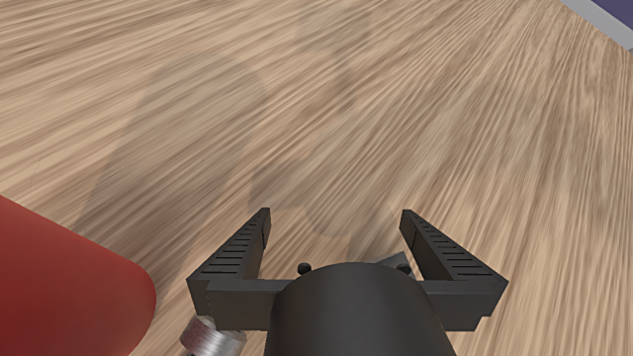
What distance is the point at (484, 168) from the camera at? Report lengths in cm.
23.8 cm.
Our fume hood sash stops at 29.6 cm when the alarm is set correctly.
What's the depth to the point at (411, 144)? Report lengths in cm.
Estimated at 22.6 cm.
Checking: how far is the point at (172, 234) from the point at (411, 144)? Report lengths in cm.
I'd say 20.9 cm.
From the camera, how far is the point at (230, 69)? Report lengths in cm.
Estimated at 20.7 cm.
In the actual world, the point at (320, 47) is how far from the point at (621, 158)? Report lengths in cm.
Just about 41.9 cm.
